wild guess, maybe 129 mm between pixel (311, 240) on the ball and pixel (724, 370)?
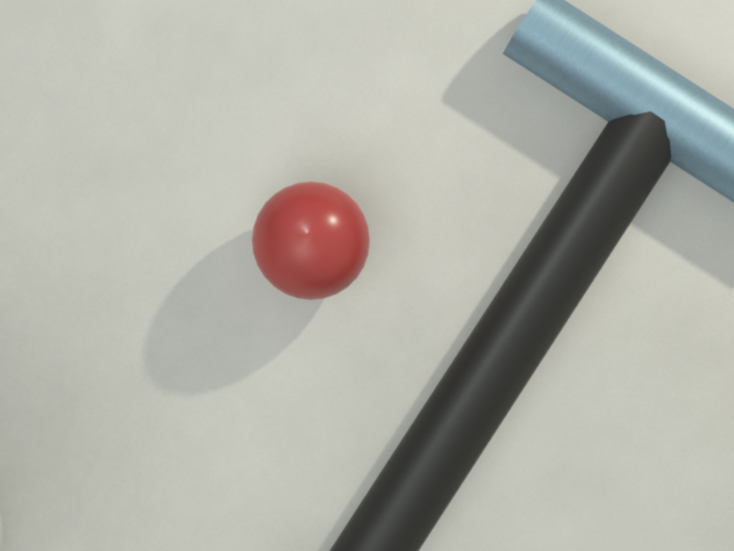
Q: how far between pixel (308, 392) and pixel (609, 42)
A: 156 mm.
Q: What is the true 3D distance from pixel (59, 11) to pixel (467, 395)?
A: 195 mm.
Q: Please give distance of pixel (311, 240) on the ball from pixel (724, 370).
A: 151 mm.
